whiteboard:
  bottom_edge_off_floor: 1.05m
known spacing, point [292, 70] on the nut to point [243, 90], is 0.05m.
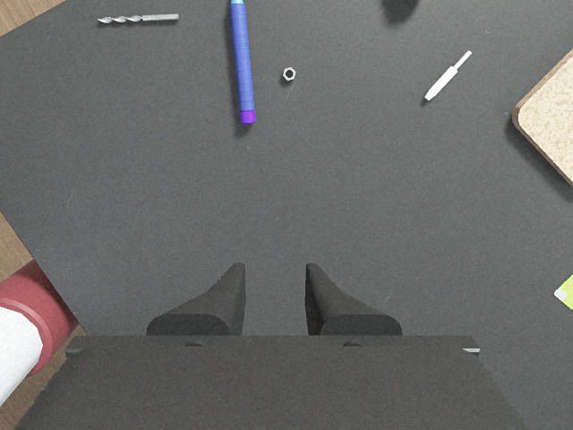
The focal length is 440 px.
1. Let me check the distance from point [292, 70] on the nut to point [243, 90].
A string stretched from point [292, 70] on the nut to point [243, 90] would measure 0.05m.
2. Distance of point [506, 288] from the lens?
Point [506, 288] is at a depth of 0.48m.
